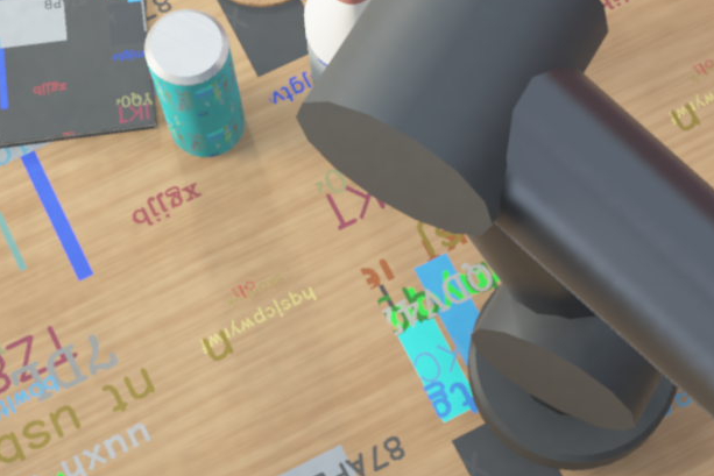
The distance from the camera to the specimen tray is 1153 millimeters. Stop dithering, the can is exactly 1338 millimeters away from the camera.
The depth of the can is 1338 millimeters.
